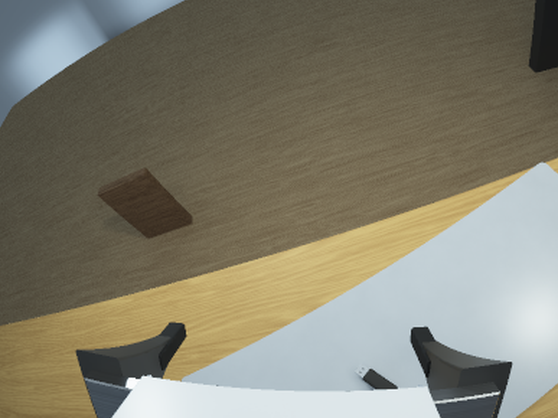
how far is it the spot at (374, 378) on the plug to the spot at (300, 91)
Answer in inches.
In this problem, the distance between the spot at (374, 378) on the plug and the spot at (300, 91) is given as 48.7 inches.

48.7 inches

